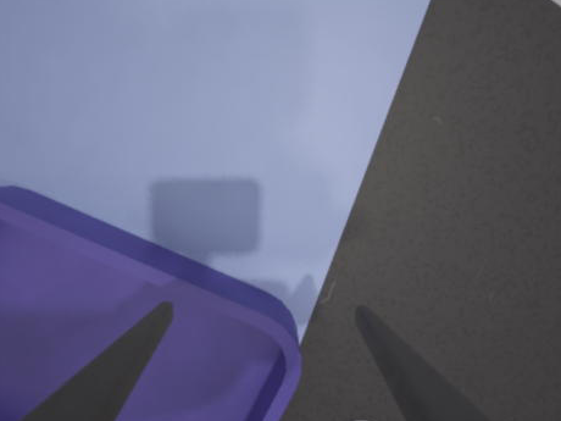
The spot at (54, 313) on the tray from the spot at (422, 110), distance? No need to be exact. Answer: 23 centimetres
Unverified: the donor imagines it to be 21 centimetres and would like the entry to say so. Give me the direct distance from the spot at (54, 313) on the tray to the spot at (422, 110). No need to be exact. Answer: 23 centimetres
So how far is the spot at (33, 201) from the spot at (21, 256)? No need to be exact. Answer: 4 centimetres
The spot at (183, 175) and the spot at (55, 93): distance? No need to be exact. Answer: 8 centimetres
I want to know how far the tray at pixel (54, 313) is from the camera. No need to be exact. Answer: 18 centimetres
